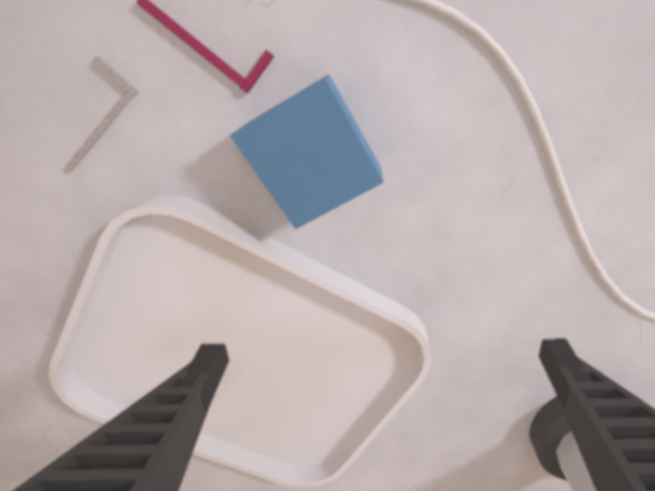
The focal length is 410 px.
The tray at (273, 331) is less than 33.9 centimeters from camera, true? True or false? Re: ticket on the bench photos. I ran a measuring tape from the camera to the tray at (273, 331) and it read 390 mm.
False
